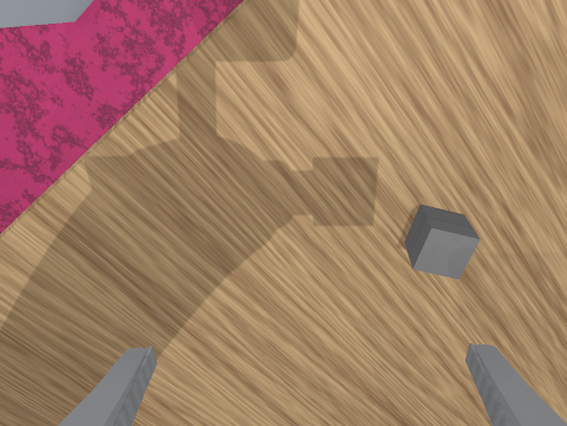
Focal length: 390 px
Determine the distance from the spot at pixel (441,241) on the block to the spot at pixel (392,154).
48 mm.

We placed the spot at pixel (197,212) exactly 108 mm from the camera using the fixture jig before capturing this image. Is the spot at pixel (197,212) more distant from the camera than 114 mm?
No.

